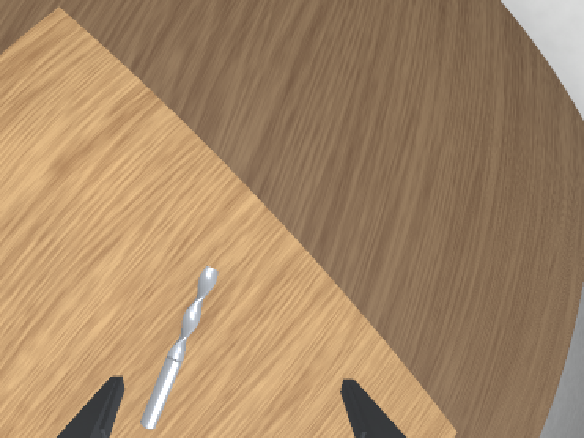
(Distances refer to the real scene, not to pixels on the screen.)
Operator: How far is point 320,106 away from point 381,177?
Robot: 57 mm
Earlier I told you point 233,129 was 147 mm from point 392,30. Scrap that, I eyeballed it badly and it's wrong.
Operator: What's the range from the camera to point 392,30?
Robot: 250 mm
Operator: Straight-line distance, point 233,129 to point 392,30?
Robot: 153 mm
